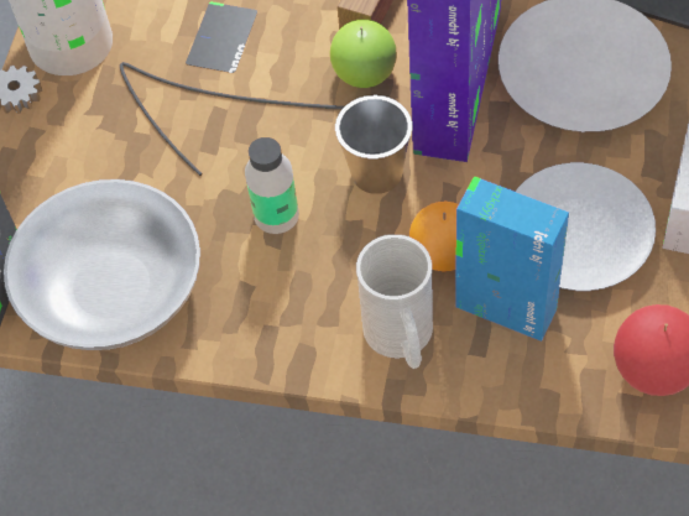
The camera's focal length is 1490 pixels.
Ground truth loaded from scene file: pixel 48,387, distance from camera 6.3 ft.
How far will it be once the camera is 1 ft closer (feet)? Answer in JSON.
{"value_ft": 5.3}
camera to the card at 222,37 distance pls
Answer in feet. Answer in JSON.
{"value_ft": 4.2}
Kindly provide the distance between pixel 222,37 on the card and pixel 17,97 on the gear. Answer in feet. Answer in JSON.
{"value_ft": 0.6}
